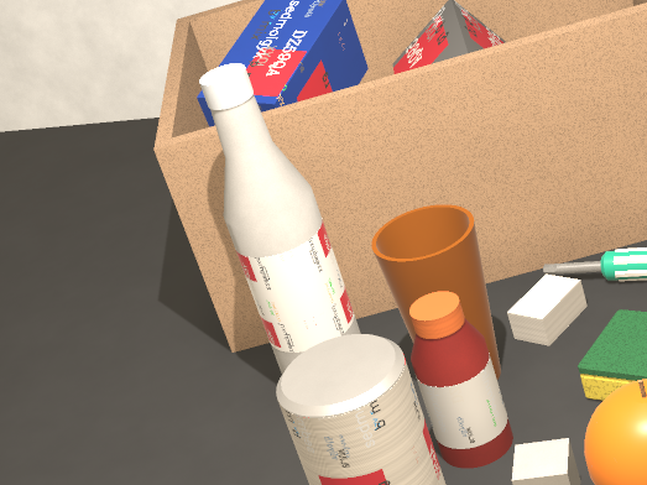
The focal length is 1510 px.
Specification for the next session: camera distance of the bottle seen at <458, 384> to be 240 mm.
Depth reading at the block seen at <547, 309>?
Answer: 988 mm
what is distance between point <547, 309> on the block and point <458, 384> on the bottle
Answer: 137 mm
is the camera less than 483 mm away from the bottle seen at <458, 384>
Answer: No
